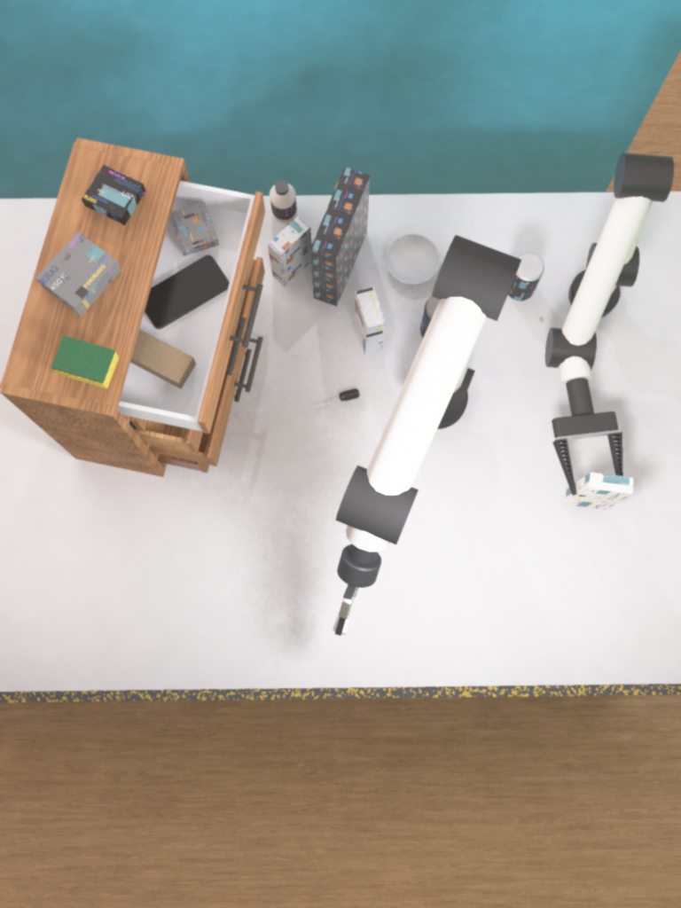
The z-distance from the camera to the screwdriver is 2.19 m.
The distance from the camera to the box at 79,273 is 1.7 m.
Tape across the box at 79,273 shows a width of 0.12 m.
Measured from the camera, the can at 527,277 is 2.3 m away.
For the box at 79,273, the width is 0.12 m.
